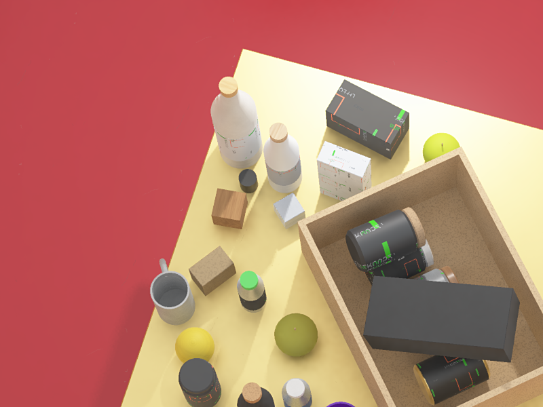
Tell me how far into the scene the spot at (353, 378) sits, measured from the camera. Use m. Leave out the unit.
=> 3.45
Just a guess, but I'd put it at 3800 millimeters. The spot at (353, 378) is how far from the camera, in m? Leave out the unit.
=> 3.45
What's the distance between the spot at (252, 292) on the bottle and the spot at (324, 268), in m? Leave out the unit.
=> 0.14
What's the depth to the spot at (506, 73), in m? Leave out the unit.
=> 4.27
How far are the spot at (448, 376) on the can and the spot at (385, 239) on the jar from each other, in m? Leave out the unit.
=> 0.25
